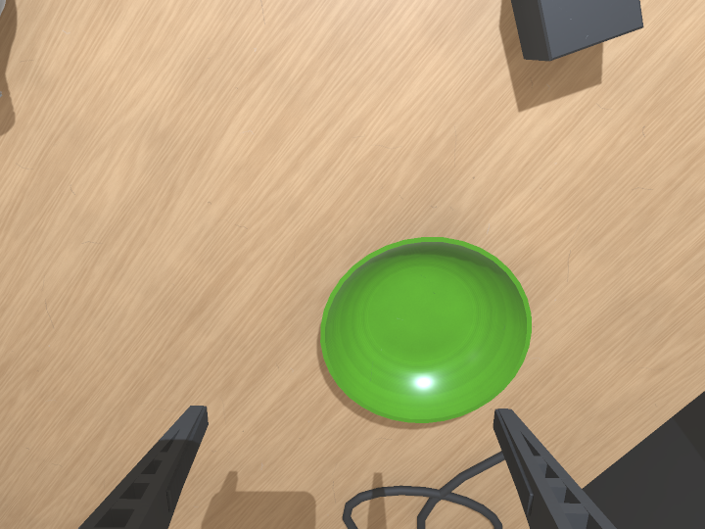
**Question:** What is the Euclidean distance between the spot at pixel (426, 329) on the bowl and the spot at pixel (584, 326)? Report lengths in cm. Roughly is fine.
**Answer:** Looks like 11cm.

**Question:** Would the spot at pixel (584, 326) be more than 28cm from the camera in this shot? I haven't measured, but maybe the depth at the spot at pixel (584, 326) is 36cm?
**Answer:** yes

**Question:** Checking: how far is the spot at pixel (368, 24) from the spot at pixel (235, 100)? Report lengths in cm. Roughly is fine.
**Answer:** That's roughly 9cm.

